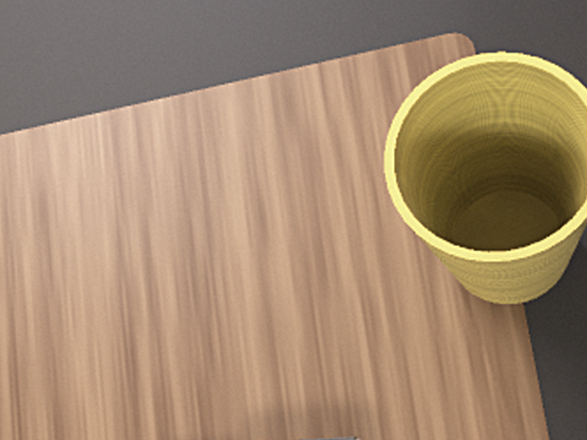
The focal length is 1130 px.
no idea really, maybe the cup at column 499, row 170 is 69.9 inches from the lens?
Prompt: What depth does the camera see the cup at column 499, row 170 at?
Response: 17.3 inches

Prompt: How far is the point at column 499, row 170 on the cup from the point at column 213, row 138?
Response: 5.1 inches

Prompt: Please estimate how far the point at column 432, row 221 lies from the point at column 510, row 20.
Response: 4.5 inches

